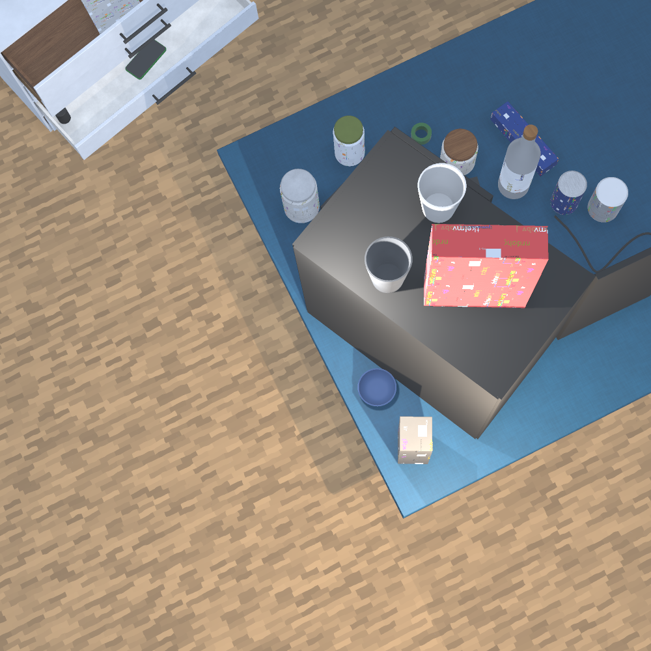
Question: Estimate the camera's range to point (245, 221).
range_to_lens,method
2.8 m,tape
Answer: The answer is 2.8 m.

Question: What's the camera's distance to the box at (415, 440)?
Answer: The camera is 1.82 m from the box at (415, 440).

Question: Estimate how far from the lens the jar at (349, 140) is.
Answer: 2.02 m from the camera.

